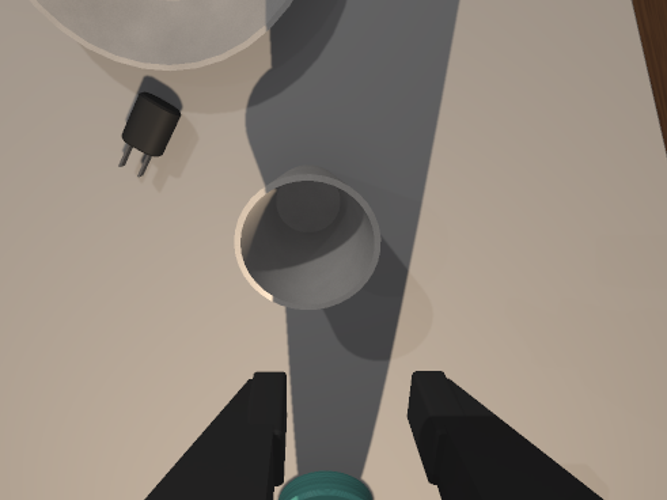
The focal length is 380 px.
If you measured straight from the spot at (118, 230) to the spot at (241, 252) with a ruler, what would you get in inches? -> 5.2
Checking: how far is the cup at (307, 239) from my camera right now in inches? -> 9.9
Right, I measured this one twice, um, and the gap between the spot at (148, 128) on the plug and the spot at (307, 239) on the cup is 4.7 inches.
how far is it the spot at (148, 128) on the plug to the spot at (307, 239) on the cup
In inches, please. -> 4.7
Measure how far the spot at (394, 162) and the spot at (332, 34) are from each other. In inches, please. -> 3.4
